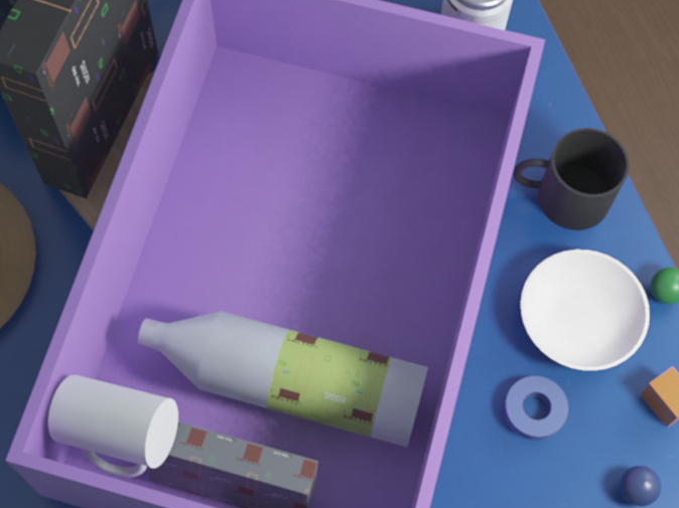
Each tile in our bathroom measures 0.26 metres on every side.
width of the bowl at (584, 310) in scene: 0.14 metres
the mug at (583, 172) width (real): 0.11 metres
